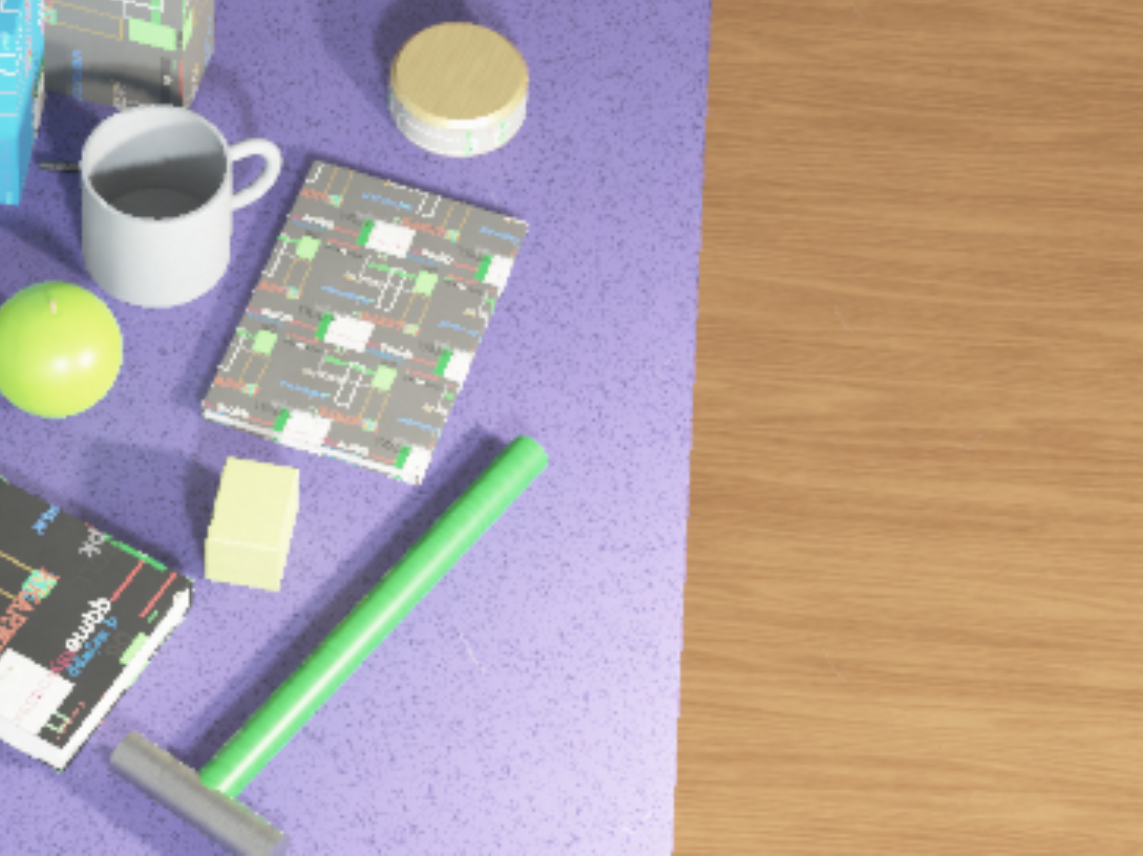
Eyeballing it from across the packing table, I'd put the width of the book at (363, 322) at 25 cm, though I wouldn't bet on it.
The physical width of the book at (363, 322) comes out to 14 cm.
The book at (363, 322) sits 357 cm from the camera.
